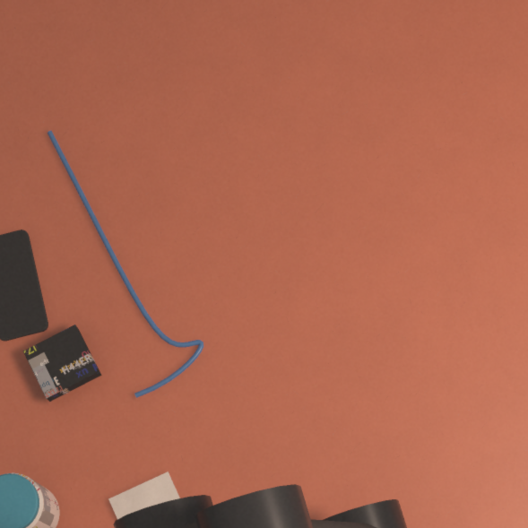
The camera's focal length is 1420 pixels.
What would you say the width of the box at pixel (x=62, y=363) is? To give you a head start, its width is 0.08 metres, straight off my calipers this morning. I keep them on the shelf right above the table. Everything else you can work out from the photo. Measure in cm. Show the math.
Physical span ≈ 8.0 cm (as stated)
There's nothing to calculate: the width is 8.0 cm.
